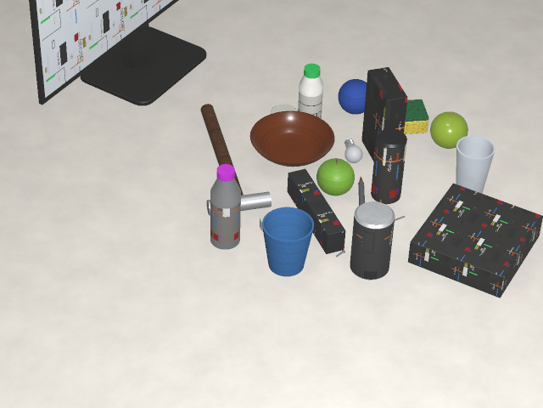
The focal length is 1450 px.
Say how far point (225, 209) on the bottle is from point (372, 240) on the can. That's roughly 0.25 meters.
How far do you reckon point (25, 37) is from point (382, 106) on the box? My estimate is 0.8 meters.
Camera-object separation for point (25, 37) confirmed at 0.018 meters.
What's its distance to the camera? I think there's been a mix-up: it looks like 2.91 meters, not 0.018 meters.
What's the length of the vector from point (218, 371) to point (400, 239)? It's about 0.44 meters.
